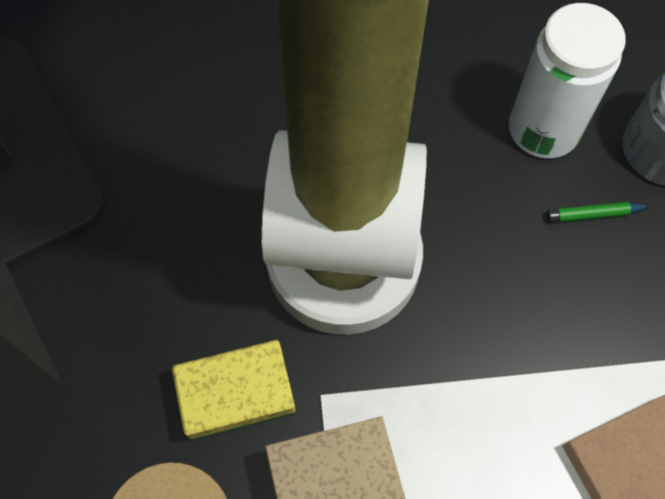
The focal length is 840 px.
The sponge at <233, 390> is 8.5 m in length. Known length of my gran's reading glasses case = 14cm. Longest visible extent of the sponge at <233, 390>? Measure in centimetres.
That 8.5 m doesn't fit this picture. I'd estimate 8.5cm.
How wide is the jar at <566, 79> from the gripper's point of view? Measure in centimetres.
about 6.4cm
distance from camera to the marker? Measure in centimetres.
about 72.1cm
